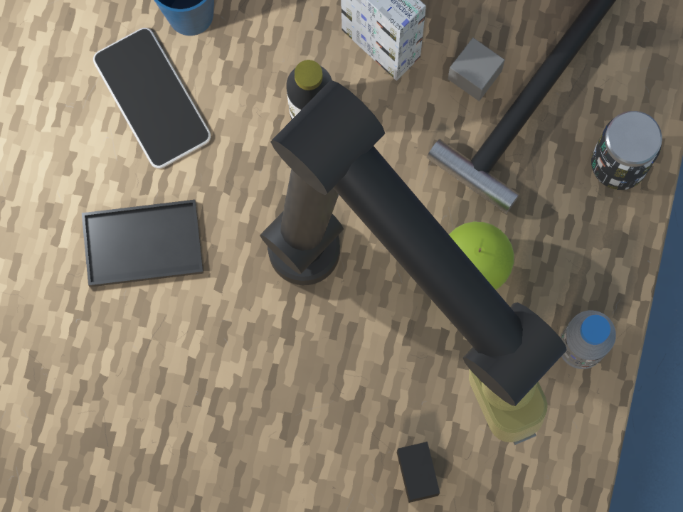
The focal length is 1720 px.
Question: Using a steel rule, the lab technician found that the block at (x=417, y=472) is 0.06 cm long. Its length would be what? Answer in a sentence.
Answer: Roughly 0.06 meters. The 0.06 cm figure must have the wrong number or unit.

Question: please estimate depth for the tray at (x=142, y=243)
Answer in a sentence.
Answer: The tray at (x=142, y=243) sits about 1.95 meters away.

